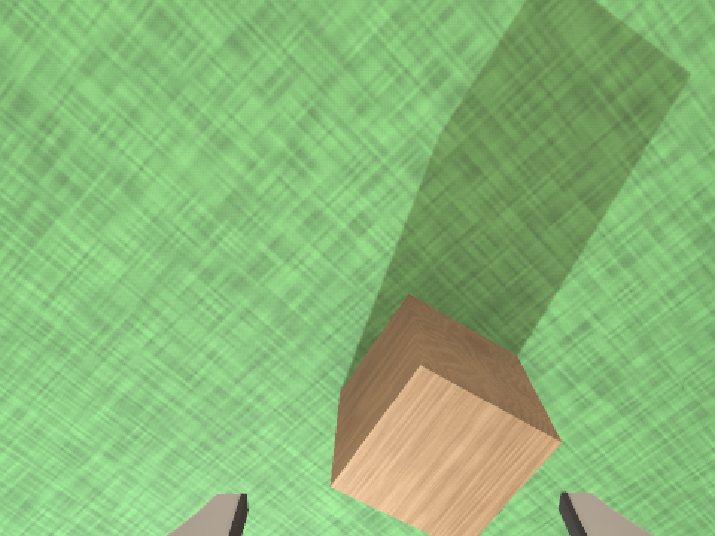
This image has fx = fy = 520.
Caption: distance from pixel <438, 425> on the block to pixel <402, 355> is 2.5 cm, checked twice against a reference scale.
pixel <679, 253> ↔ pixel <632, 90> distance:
6.6 cm
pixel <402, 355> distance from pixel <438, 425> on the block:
2.5 cm
